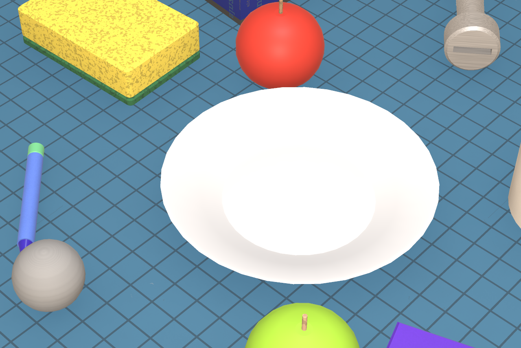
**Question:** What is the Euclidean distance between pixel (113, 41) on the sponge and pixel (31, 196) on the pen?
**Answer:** 131 mm.

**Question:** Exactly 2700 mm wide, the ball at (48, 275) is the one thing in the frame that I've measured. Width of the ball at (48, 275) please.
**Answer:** I think there's been a mix-up: it looks like 39 mm, not 2700 mm.

